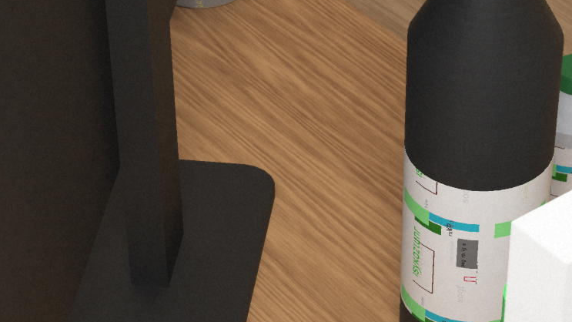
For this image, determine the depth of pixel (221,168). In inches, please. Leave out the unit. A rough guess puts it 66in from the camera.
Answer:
50.9
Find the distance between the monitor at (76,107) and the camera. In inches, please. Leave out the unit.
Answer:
40
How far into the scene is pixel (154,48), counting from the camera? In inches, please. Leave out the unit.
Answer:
42.8
